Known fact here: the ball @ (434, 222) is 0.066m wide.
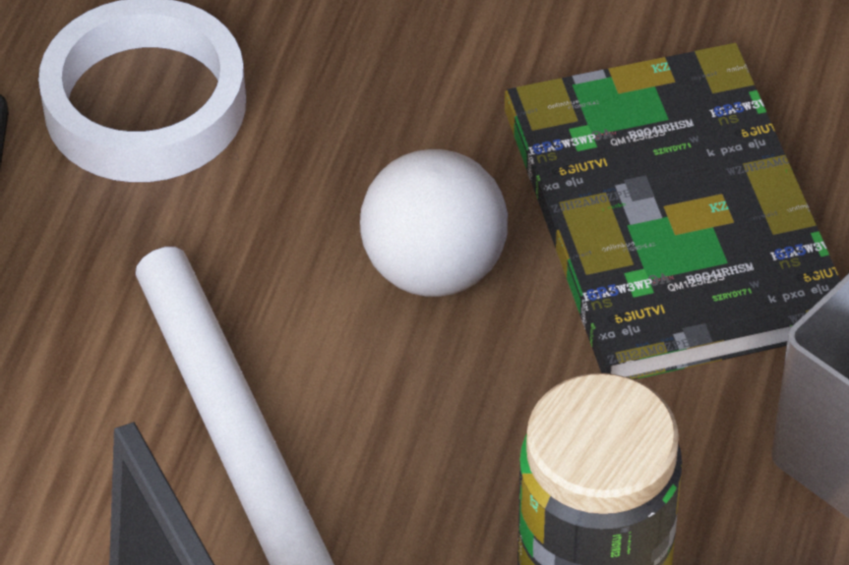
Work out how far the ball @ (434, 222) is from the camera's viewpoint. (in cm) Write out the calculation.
Actual size ≈ 6.6 cm (given)
Opposite edges: (360, 223), (507, 223)
Size in pixels = 507 - 360 = 147 px
Focal length ≈ 2940 px
Depth = focal length · actual size / size in pixels = 2940 · 6.6 / 147 = 132.0 cm
